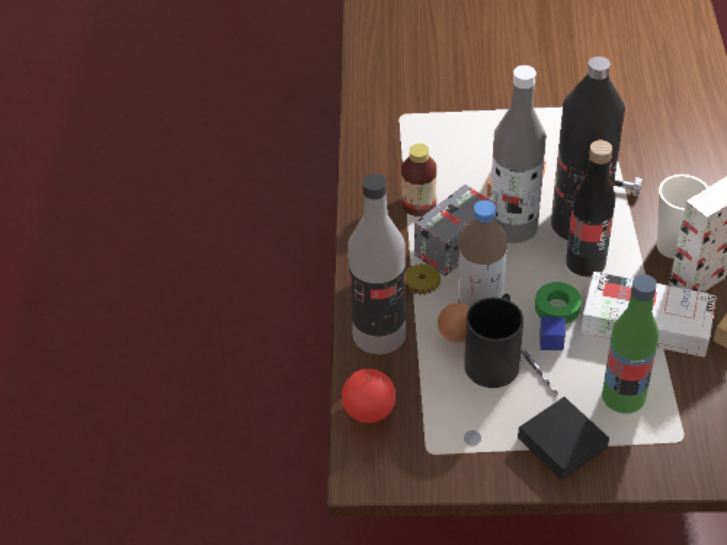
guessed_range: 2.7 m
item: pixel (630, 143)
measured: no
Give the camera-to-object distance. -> 2.18 m
